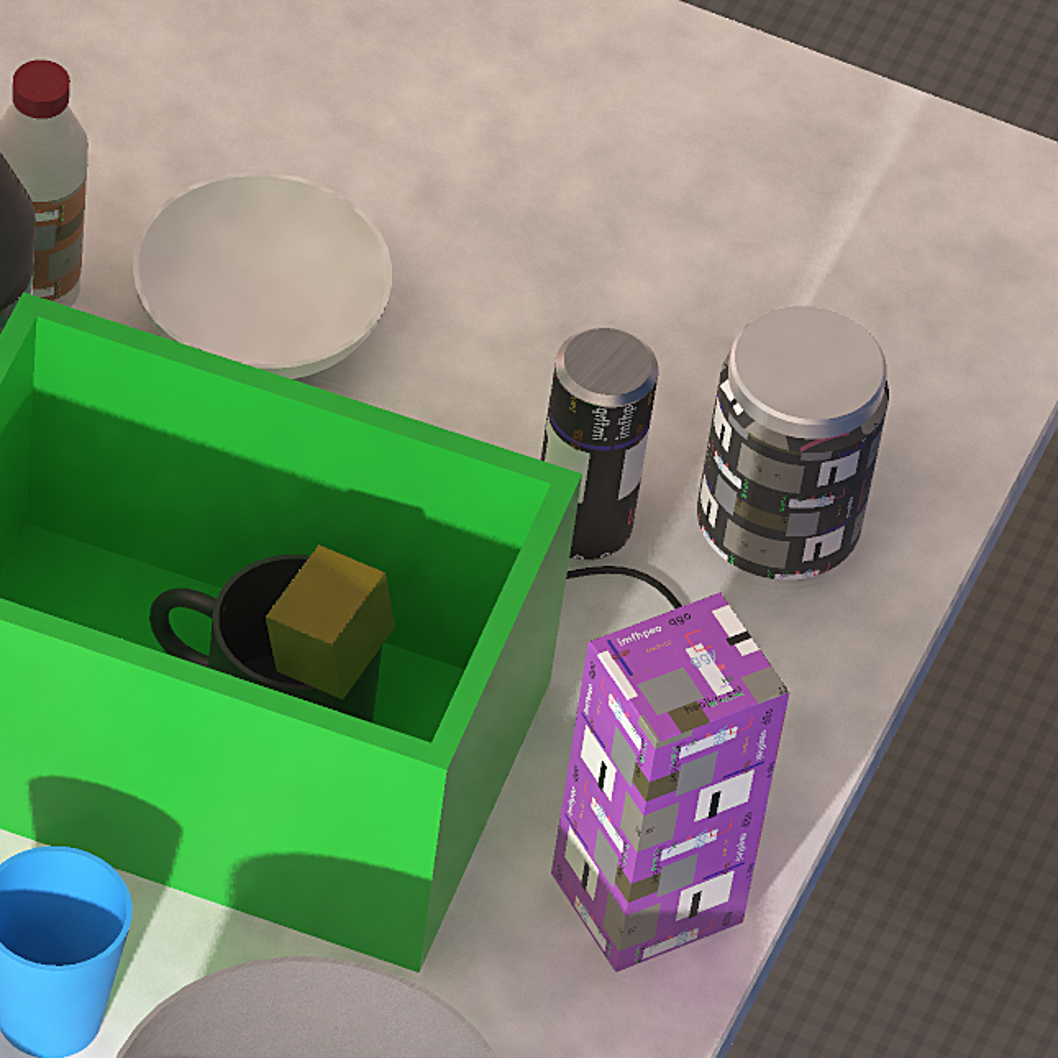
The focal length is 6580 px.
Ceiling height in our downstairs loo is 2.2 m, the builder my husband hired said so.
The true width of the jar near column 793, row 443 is 0.09 m.
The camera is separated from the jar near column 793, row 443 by 3.36 m.
